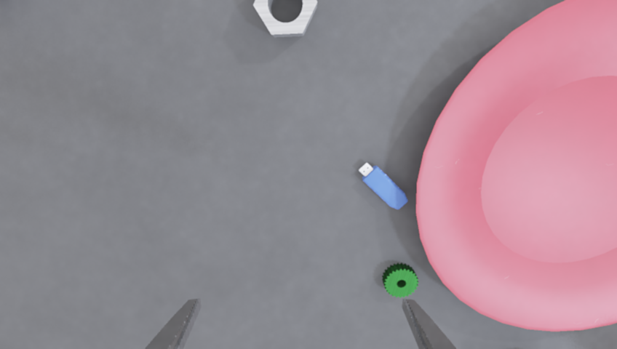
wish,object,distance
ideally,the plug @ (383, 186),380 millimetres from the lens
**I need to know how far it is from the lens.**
~228 millimetres

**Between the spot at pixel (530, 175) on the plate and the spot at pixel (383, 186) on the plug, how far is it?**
~106 millimetres

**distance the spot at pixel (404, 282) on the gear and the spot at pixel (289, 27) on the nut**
~206 millimetres

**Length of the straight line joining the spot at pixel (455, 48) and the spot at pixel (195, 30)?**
~168 millimetres

